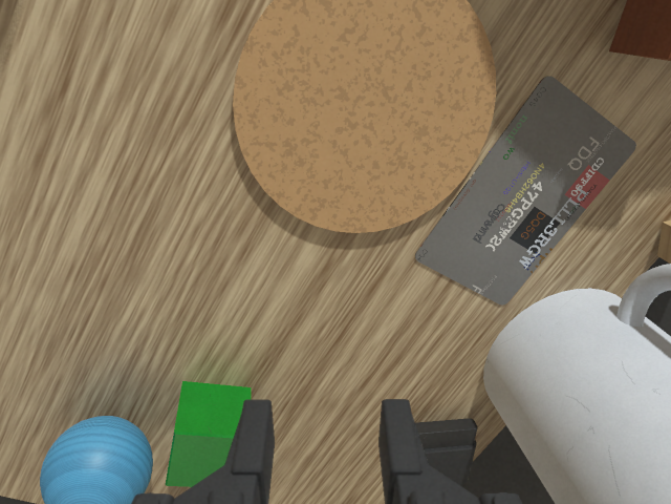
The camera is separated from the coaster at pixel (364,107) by 17.2 cm.
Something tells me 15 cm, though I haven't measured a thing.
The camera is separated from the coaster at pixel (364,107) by 17.2 cm.
